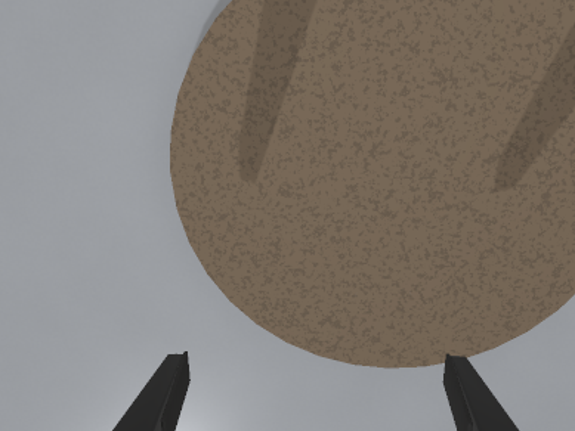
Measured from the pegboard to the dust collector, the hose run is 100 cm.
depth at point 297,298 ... 14.4 cm
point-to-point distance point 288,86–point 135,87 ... 3.4 cm
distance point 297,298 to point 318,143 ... 3.9 cm
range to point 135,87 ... 13.1 cm
